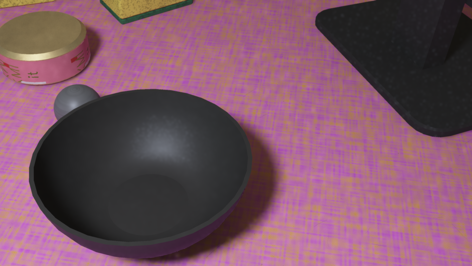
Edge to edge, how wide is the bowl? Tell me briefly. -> About 144 millimetres across.
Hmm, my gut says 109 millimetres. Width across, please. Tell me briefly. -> 144 millimetres, roughly.
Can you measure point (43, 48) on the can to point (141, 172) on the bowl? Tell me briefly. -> I'd say 162 millimetres.
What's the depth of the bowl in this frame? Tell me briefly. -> It's about 417 millimetres away.
